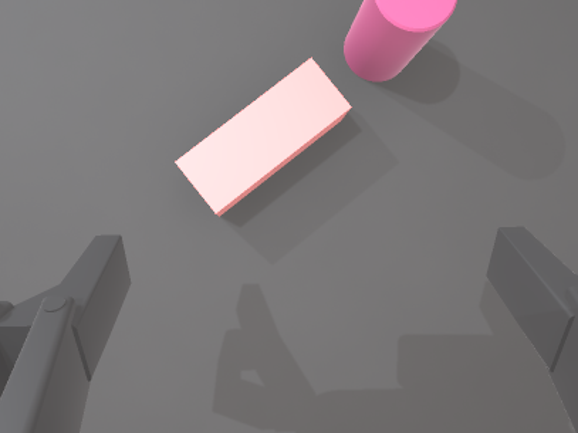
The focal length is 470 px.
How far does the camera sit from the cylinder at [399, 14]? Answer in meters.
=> about 0.179 m
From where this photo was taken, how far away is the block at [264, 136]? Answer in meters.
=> about 0.206 m
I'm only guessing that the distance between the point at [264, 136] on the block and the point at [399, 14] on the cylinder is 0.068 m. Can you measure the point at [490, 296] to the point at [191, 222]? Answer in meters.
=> about 0.153 m
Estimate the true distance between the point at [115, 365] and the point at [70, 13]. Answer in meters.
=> about 0.174 m
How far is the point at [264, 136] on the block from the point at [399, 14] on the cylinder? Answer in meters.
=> about 0.073 m
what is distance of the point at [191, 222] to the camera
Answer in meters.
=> about 0.226 m
